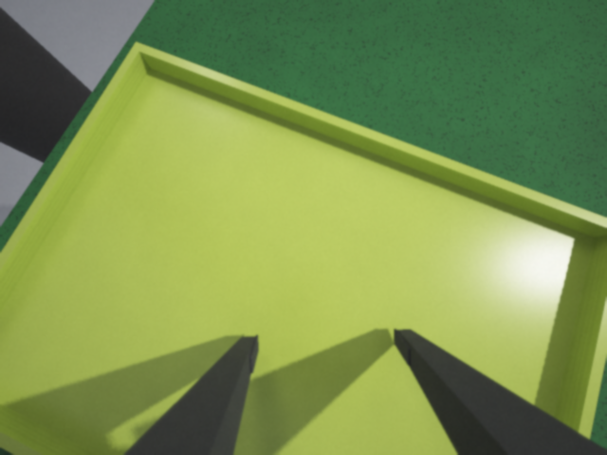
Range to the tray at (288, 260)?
15 cm
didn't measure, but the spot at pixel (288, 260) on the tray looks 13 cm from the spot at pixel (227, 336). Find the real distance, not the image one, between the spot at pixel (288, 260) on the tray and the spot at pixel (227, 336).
4.8 cm
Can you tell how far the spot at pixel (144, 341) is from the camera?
14.2 cm
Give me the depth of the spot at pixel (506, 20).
18.3 cm
